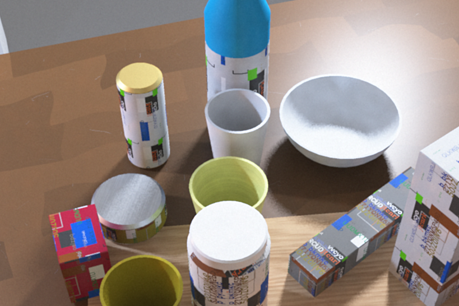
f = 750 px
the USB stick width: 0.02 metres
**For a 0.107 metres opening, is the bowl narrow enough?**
no

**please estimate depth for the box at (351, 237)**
about 0.834 metres

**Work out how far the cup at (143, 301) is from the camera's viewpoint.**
about 0.793 metres

